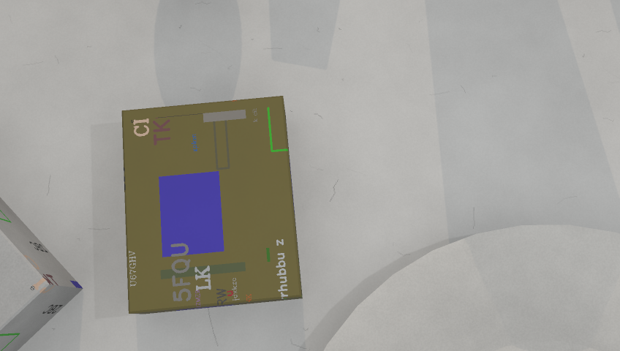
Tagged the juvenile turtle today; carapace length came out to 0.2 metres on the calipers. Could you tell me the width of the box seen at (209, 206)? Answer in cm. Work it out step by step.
Depth ≈ 27.0 cm
Edge pixels: (125, 212), (293, 197)
Size in the image = √((293 - 125)² + (212 - 197)²) = 169 px
Focal length ≈ 640 px
True size = depth × size in the image / focal length = 27.0 × 169 / 640 = 7.1 cm
